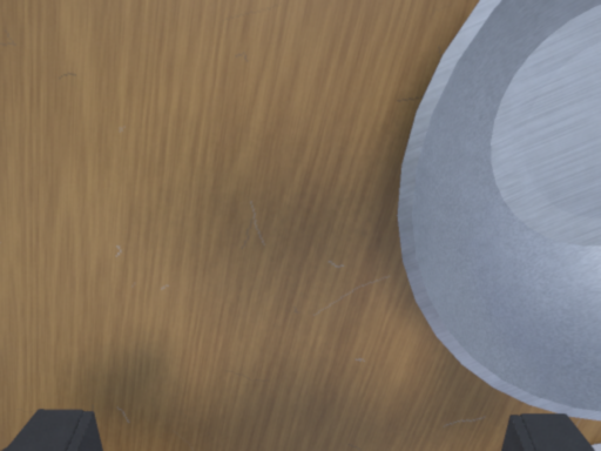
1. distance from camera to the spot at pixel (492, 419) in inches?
8.2
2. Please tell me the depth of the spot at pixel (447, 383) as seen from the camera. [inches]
7.9
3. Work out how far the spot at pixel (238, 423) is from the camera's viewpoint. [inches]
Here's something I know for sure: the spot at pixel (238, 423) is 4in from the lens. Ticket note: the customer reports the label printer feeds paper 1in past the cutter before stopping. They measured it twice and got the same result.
4
